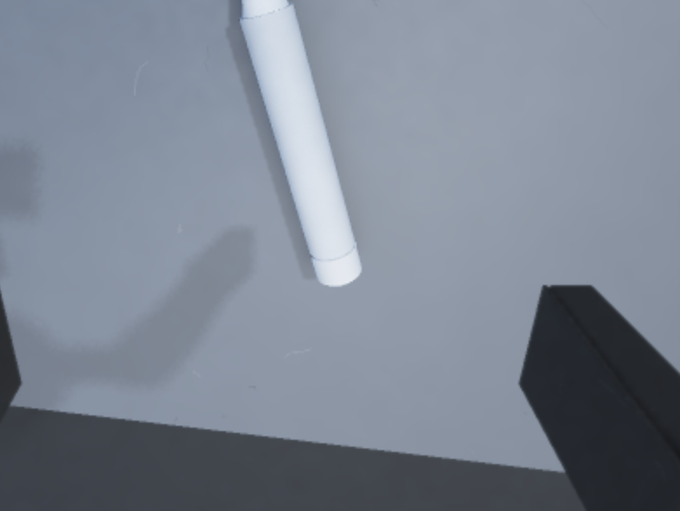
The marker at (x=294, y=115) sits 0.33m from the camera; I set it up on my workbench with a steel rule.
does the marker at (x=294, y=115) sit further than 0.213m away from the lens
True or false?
true

